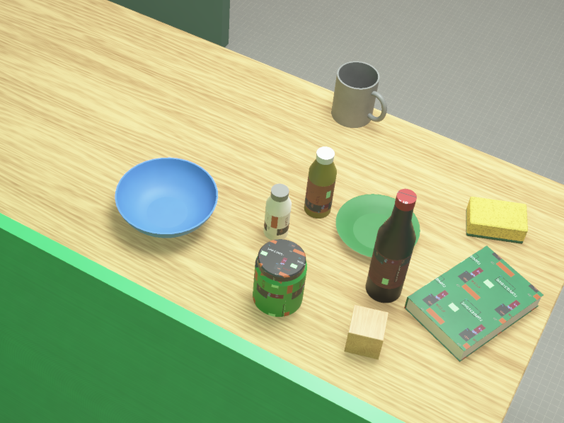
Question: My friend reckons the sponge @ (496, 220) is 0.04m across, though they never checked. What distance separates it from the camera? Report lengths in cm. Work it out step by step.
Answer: Actual size ≈ 7.0 cm
Edges: (494, 239), (499, 200)
Size in the image = √((499 − 494)² + (239 − 200)²) = 39 px
Focal length ≈ 940 px
Depth = focal length × actual size ÷ size in the image = 940 × 7.0 ÷ 39 = 168.7 cm
